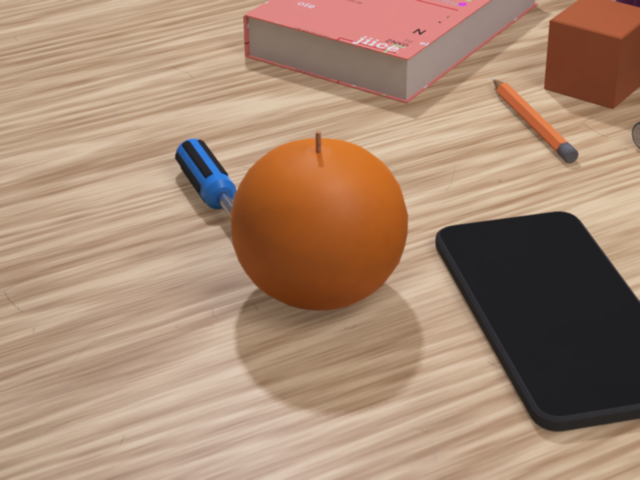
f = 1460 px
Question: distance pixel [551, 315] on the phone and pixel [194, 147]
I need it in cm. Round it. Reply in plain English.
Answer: ~22 centimetres

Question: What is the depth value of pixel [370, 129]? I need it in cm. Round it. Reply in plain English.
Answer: Approximately 83 centimetres.

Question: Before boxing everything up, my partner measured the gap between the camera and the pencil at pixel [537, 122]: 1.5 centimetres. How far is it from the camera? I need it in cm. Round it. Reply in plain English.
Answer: I think there's been a mix-up: it looks like 82 centimetres, not 1.5 centimetres.

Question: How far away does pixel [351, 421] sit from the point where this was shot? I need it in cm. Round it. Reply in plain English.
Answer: Its depth is about 62 centimetres.

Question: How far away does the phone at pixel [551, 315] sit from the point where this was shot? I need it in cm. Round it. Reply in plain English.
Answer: Its depth is about 66 centimetres.

